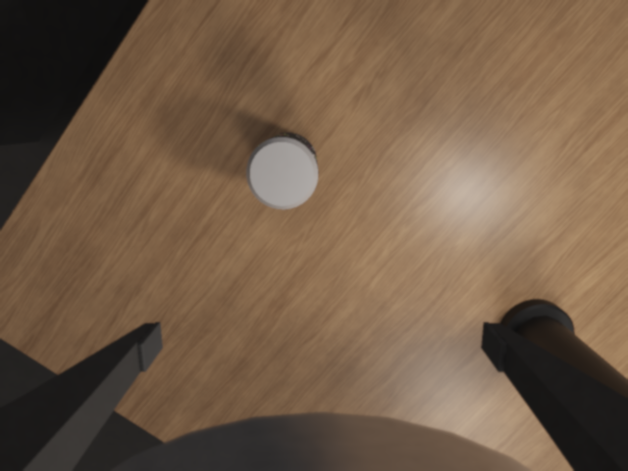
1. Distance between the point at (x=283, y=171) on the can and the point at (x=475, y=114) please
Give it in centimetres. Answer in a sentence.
As the crow flies, the point at (x=283, y=171) on the can to the point at (x=475, y=114) is 25 centimetres.
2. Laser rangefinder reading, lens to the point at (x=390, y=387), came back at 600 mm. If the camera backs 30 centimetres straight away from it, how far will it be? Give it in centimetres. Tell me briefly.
That comes to 90 centimetres.
